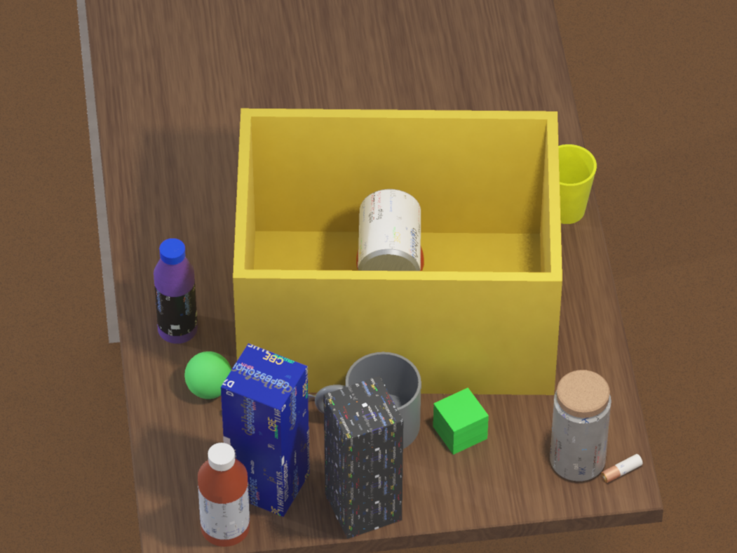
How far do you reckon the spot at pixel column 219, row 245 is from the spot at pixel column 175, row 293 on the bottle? It's about 0.19 m.
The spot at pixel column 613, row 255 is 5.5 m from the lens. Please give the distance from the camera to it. The camera is 5.5 m from the spot at pixel column 613, row 255.
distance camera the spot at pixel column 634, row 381 4.21 m.
